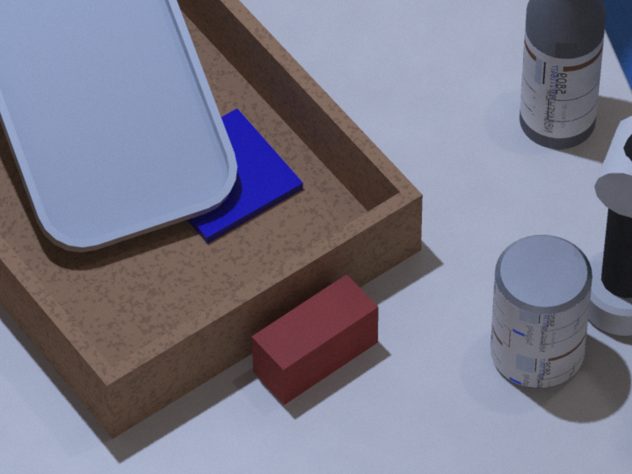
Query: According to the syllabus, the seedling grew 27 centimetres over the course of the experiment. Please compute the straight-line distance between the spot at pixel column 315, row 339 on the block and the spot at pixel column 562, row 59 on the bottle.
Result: That's roughly 30 centimetres.
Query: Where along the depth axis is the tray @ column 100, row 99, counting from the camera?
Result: It's roughly 273 centimetres from the lens.
